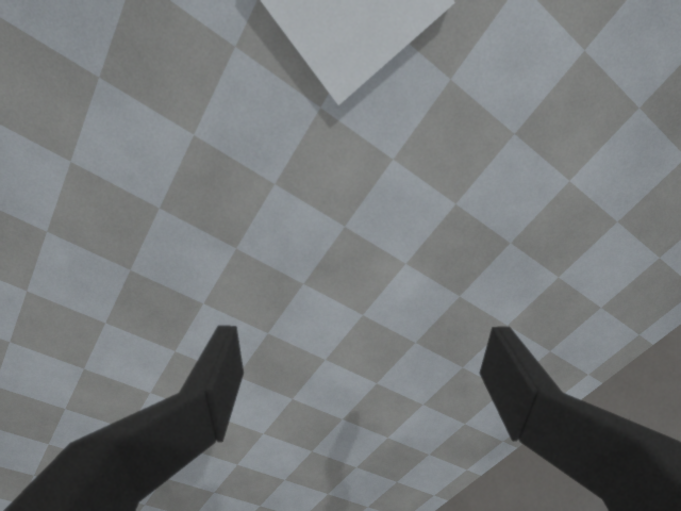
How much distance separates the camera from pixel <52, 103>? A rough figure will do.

13 cm

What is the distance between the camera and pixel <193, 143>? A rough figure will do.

14 cm

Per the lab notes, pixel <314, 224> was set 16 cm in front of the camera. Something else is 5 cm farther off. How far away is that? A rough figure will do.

21 cm

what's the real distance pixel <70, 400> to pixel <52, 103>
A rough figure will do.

16 cm

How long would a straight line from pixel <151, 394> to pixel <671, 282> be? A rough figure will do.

30 cm

